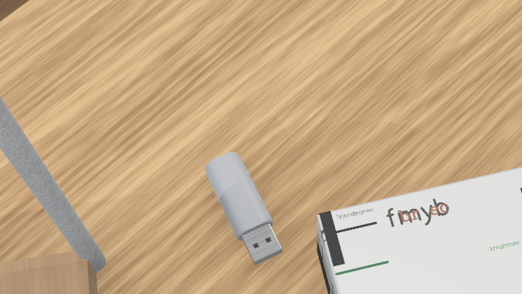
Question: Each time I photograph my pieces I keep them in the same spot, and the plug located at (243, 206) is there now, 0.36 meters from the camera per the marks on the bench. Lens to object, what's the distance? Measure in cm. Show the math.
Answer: Depth = 36.0 cm (your figure)
So the depth is 36.0 cm.
